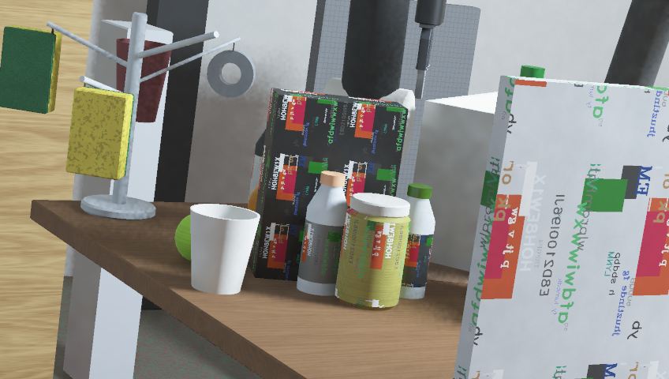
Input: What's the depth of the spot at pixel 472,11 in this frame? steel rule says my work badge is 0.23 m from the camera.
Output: 3.99 m from the camera.
